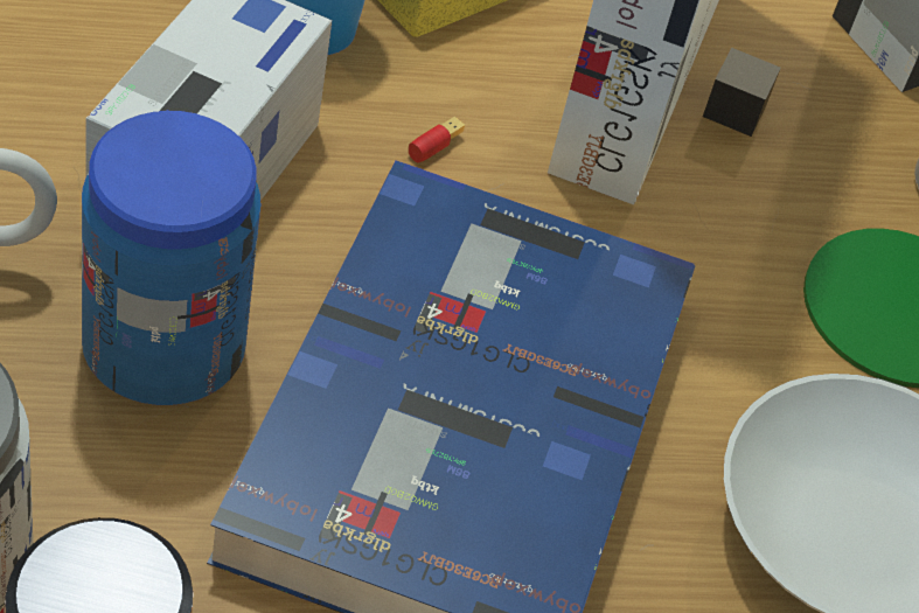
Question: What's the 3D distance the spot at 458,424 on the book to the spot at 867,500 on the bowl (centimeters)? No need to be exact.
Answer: Roughly 20 centimetres.

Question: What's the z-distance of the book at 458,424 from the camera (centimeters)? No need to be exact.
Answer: It's roughly 86 centimetres from the lens.

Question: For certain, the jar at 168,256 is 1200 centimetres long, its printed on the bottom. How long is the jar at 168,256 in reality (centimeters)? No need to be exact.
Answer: Roughly 14 centimetres. The 1200 centimetres figure must have the wrong number or unit.

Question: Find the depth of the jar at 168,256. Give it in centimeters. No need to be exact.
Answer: Roughly 80 centimetres from the viewpoint.

